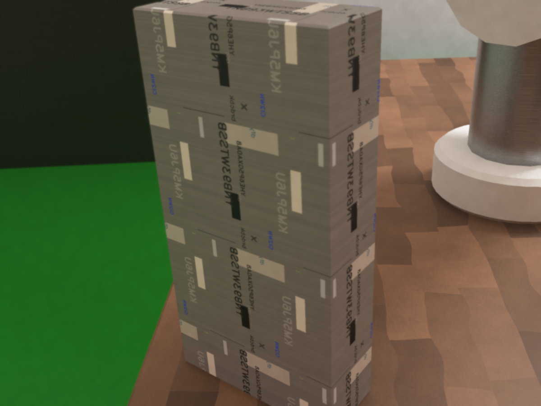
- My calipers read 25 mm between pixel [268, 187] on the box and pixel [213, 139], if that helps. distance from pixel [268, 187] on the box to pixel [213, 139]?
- 25 mm
